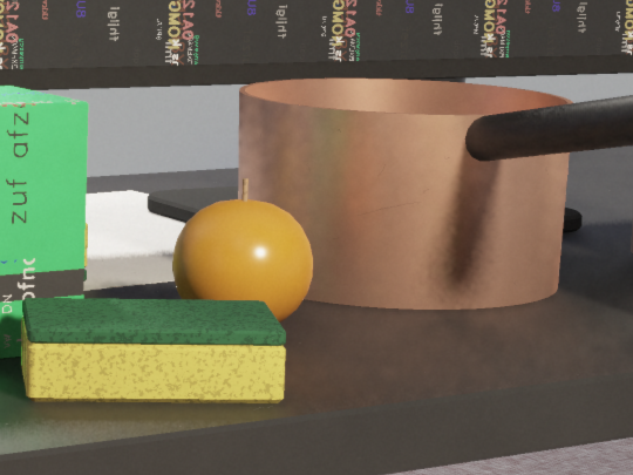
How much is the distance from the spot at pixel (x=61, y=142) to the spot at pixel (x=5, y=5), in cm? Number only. 28.7
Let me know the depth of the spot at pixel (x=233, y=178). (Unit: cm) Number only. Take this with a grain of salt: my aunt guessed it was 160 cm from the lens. 165.5
